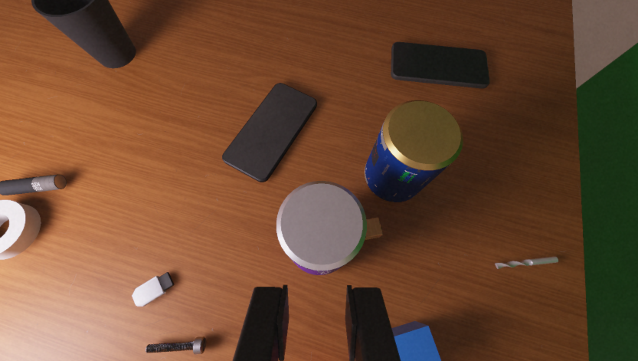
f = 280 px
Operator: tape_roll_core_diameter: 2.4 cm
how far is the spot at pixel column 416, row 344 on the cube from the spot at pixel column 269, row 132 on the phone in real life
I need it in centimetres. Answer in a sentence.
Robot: Measured in 3D, the distance from the spot at pixel column 269, row 132 on the phone to the spot at pixel column 416, row 344 on the cube is 28.7 cm.
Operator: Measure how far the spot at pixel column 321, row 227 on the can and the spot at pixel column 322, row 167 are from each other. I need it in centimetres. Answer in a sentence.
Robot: From the spot at pixel column 321, row 227 on the can to the spot at pixel column 322, row 167 it is 14.8 cm.
